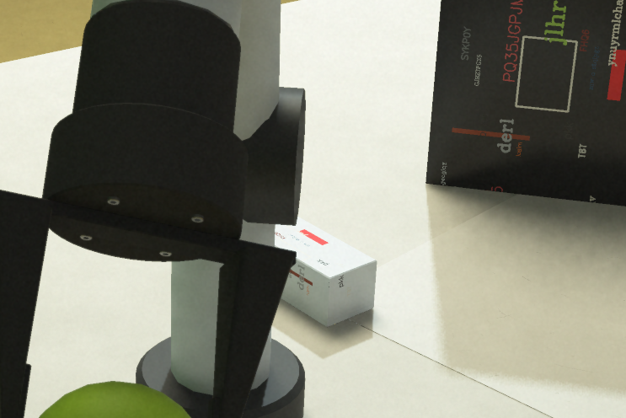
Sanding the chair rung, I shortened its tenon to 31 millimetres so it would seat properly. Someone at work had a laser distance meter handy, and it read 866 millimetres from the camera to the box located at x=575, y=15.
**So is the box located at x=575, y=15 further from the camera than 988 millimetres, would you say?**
No.

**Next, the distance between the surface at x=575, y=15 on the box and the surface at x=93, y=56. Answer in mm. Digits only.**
496

